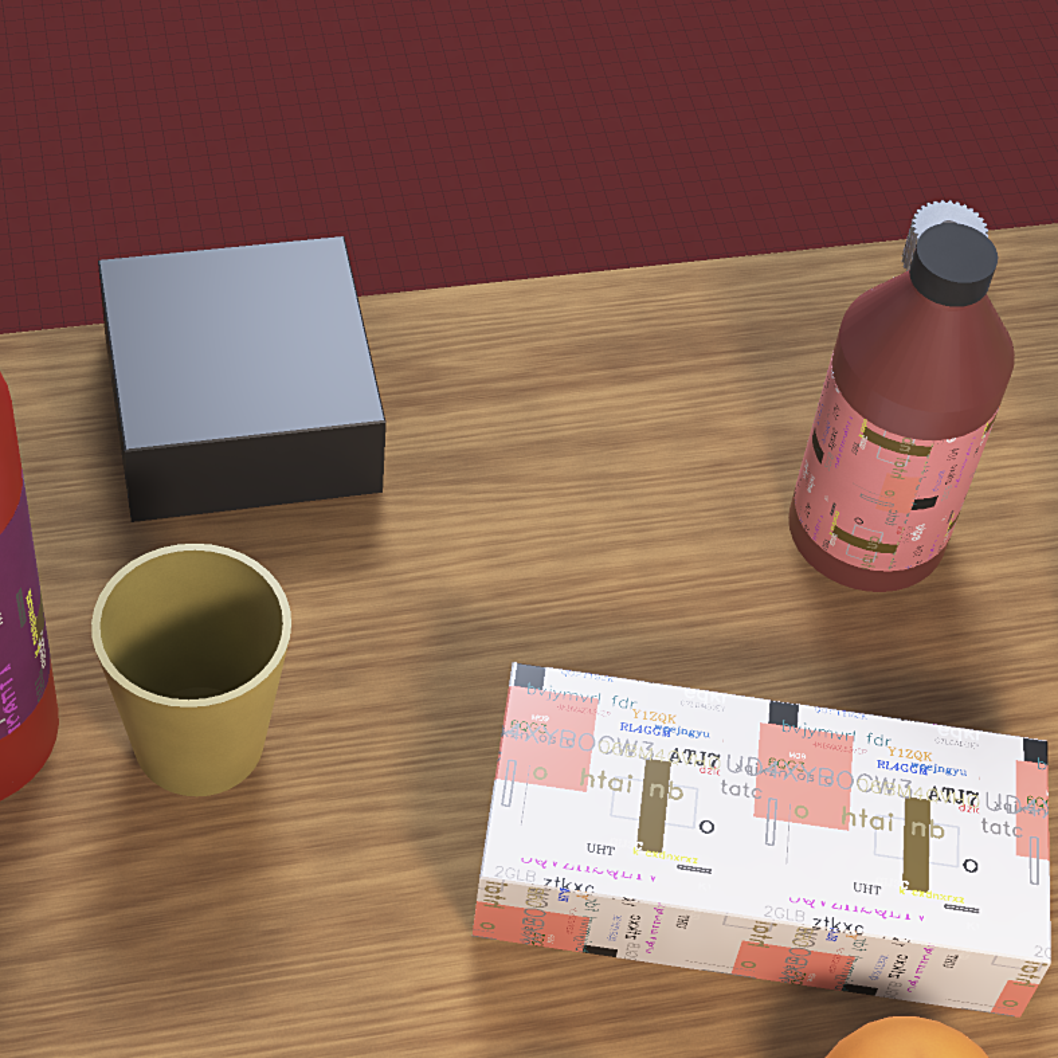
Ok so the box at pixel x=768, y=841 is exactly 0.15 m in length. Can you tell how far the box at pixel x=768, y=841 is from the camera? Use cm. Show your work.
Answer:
Physical span ≈ 15.0 cm (from the question)
Opposite edges: (491, 798), (1049, 881)
Span in the image = sqrt((1049 - 491)^2 + (881 - 798)^2) = 564 px
Focal length ≈ 2340 px
Depth = focal length * physical span / span in the image = 2340 * 15.0 / 564 = 62.2 cm
